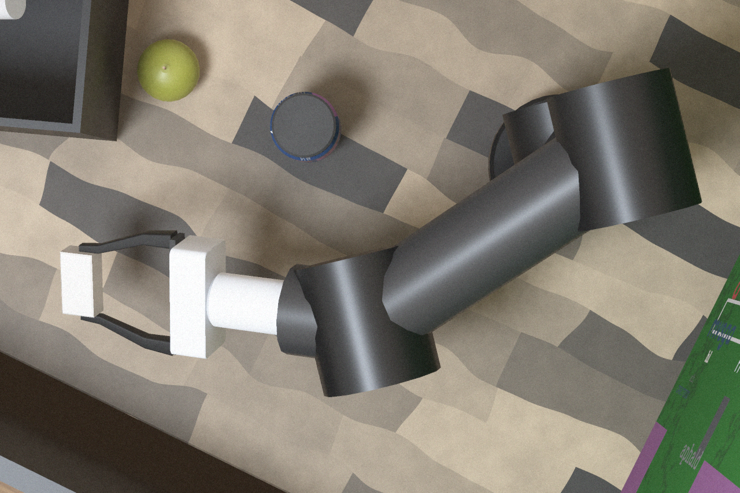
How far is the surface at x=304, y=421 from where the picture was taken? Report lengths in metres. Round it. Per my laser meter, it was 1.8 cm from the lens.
I think there's been a mix-up: it looks like 1.8 m, not 1.8 cm.
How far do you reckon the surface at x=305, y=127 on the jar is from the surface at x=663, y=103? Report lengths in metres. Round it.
~0.4 m
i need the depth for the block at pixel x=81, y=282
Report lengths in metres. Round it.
~1.7 m
